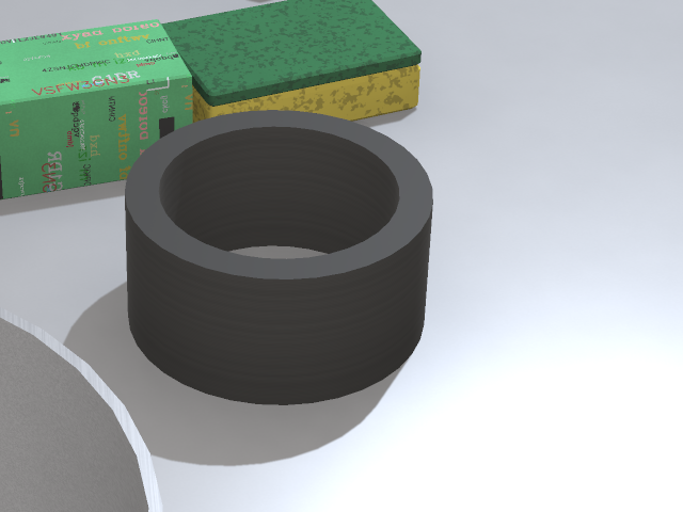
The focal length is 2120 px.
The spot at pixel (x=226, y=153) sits 70.1 centimeters from the camera.
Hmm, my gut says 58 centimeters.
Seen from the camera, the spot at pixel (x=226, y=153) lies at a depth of 70.1 centimeters.
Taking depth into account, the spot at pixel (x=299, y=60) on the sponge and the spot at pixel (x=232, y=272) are 17 centimeters apart.
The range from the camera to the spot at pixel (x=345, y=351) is 65.2 centimeters.
